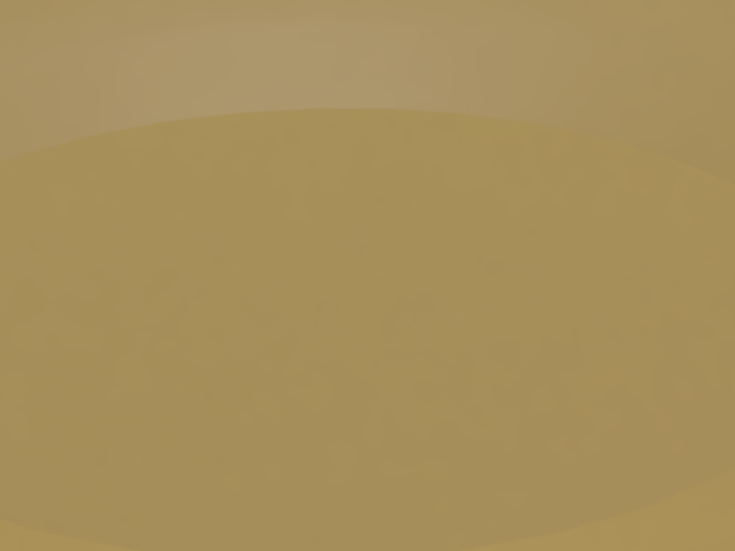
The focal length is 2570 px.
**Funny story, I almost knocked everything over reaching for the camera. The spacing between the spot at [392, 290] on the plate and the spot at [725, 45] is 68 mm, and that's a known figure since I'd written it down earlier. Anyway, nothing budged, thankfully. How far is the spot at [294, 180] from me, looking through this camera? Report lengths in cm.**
29.2

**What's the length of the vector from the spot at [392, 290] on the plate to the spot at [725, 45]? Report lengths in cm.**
6.8

